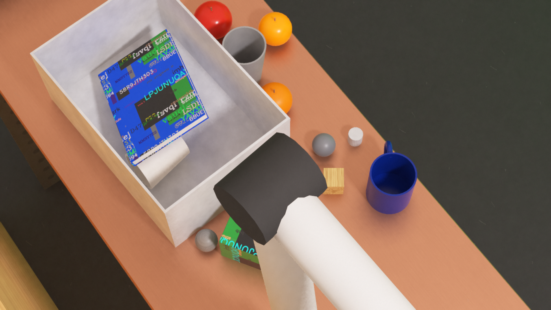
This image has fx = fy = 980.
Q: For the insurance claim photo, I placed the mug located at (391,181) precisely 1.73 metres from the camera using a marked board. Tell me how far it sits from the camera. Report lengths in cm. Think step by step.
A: Depth ~ 173.0 cm (your figure)
No estimate is needed, so the answer is 173.0 cm.
